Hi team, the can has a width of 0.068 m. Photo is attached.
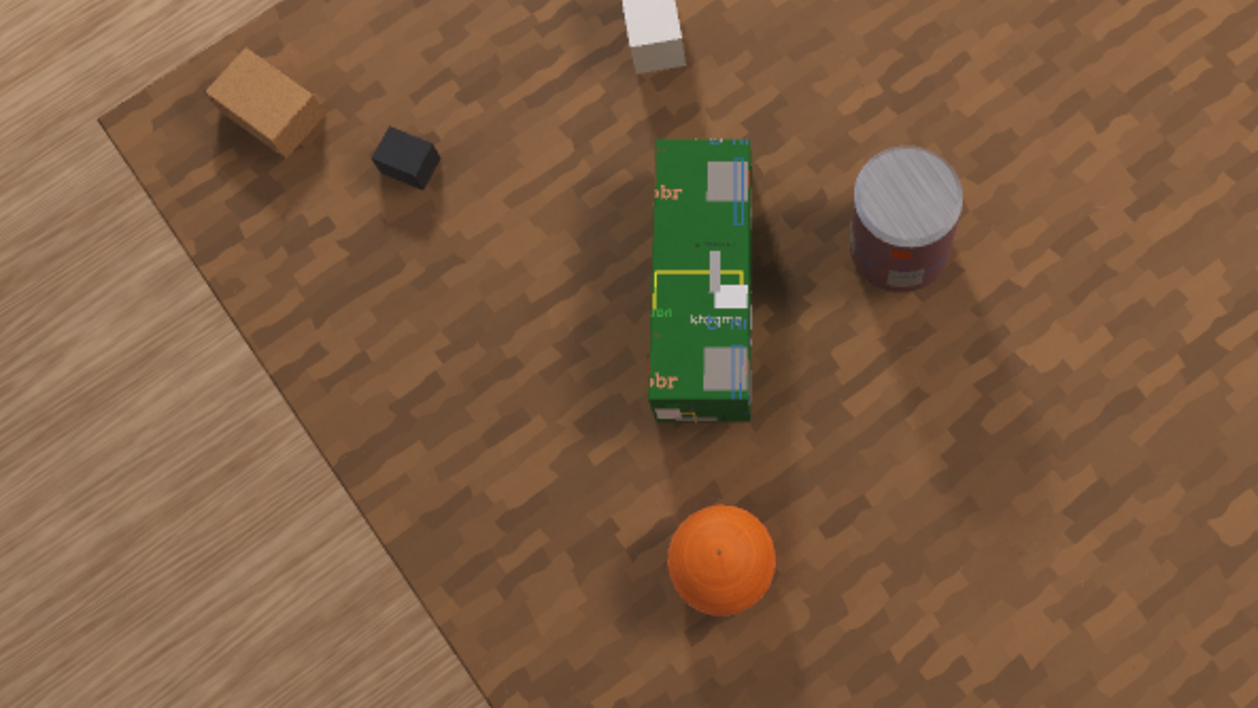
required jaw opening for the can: 0.068 m
